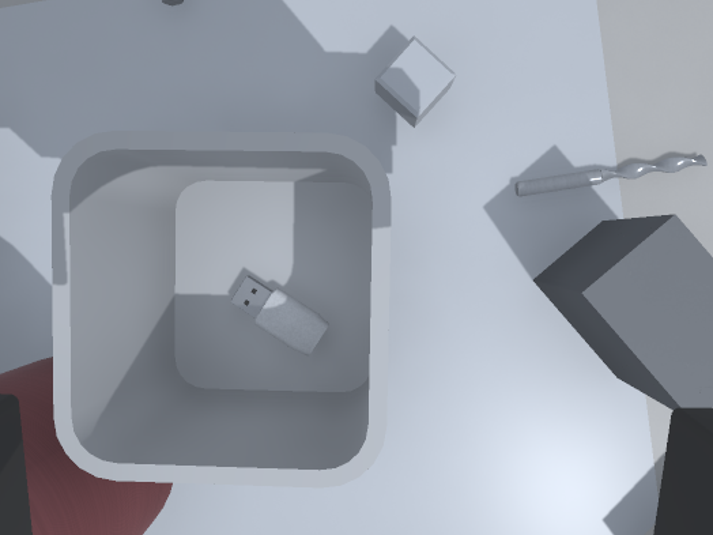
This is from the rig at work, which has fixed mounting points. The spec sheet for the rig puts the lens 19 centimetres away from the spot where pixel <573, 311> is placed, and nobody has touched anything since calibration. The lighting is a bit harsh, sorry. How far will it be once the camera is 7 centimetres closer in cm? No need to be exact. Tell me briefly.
That would be 12 centimetres.
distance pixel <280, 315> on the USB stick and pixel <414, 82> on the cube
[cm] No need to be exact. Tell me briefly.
It comes to 10 centimetres.
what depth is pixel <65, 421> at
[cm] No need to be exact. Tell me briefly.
14 centimetres from the camera.
